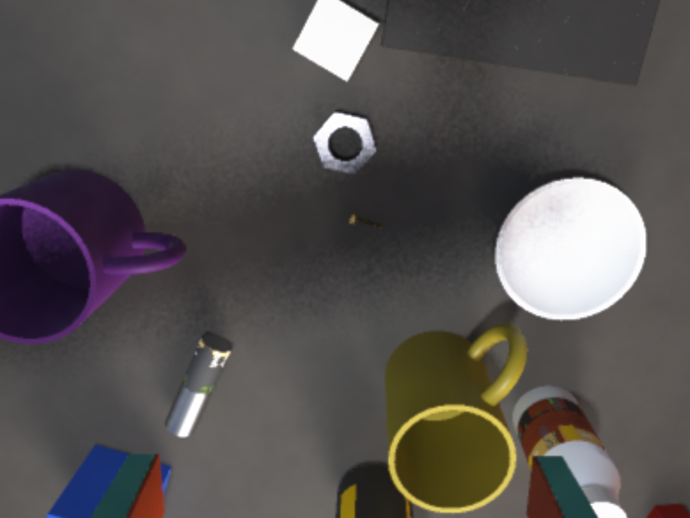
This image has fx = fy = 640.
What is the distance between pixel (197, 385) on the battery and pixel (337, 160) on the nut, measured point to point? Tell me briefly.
Approximately 6.8 inches.
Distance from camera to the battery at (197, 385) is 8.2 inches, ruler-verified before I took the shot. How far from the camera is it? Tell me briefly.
8.2 inches, going by the figure you gave.
